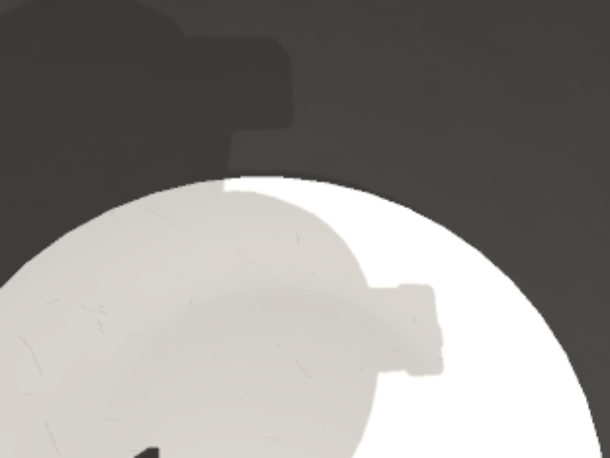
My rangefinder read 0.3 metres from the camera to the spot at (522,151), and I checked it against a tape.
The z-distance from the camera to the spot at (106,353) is 0.197 metres.
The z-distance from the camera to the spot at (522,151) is 0.3 metres.
